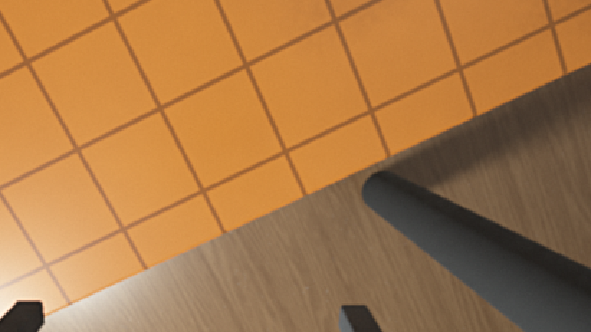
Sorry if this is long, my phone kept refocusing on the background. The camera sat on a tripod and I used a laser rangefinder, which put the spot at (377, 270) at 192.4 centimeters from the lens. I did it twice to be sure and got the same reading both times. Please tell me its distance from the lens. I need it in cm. 192.4 centimeters.
